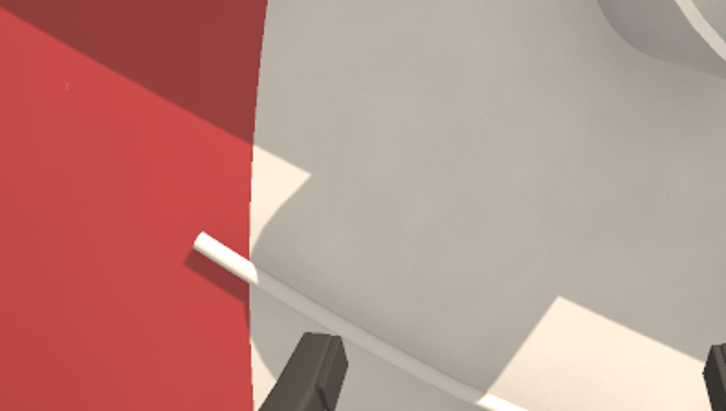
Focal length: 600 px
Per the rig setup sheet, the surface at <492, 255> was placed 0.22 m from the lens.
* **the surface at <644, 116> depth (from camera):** 0.203 m.
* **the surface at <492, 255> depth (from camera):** 0.22 m.
